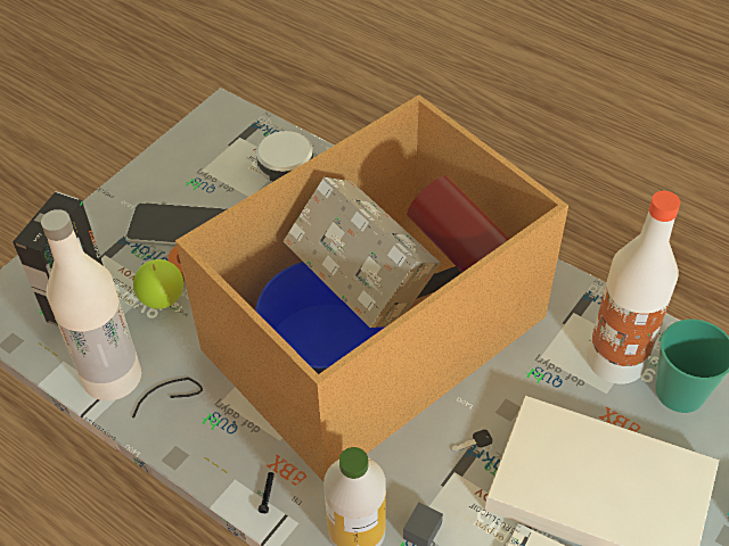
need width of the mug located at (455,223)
About 6.7 cm
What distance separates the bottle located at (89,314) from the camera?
About 118.5 cm
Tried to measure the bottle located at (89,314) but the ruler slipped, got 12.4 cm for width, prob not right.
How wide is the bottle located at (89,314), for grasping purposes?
About 7.4 cm
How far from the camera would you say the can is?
About 154.8 cm
